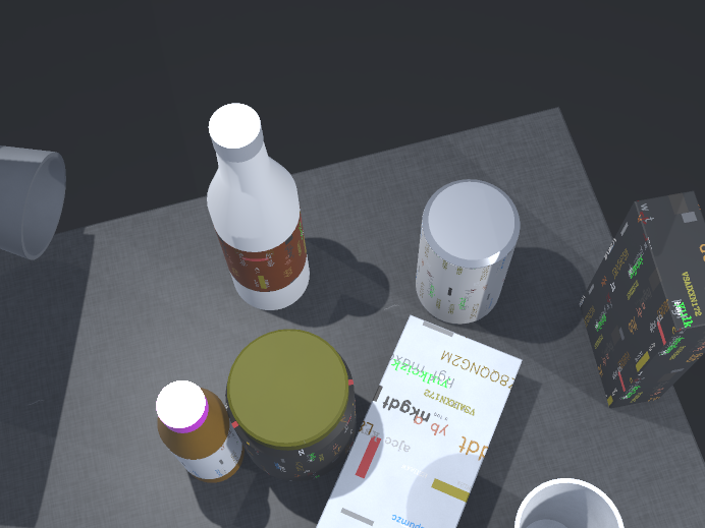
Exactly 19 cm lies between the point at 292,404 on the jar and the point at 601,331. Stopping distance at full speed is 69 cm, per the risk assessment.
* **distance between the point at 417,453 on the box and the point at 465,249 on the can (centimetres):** 12
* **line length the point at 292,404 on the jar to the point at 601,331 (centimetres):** 19
